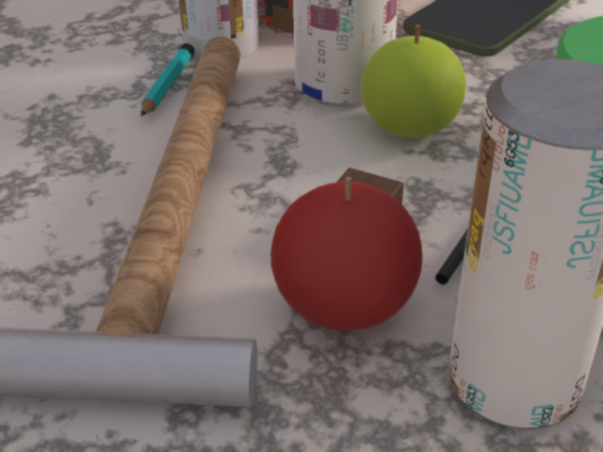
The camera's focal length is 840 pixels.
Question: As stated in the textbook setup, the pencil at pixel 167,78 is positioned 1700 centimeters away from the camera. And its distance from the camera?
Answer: It looks closer to 54.1 centimeters, so I'd double-check that 1700 centimeters.

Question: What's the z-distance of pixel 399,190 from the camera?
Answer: around 42.8 centimeters

